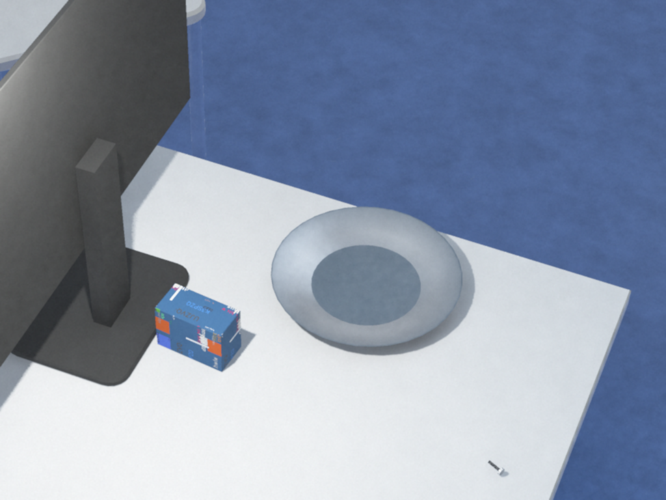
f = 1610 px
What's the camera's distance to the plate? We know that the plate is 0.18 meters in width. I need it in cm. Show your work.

True size = 18.0 cm (given)
Edge pixels: (271, 272), (461, 281)
Apparent size = √((461 - 271)² + (281 - 272)²) = 190 px
Distance = focal length · true size / apparent size = 1610 · 18.0 / 190 = 152.5 cm
